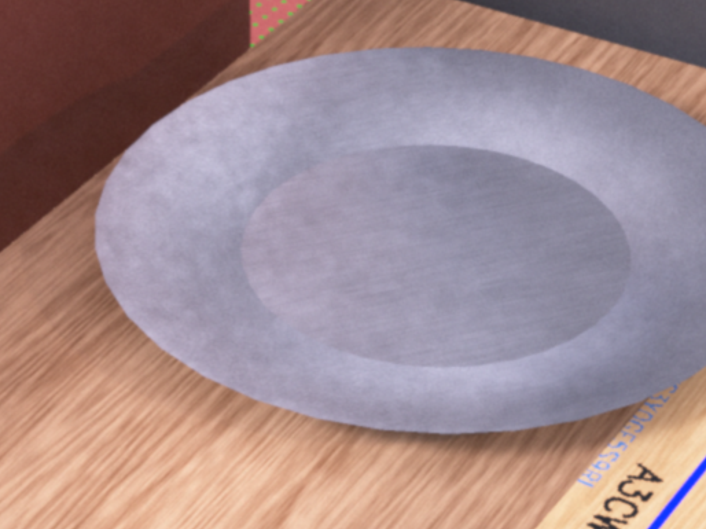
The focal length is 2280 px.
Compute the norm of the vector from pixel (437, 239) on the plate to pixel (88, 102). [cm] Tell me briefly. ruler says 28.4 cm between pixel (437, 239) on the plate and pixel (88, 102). 28.4 cm
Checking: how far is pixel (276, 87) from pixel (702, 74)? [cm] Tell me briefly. Straight line: 25 cm.
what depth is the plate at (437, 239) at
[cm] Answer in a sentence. That's 115.9 cm.
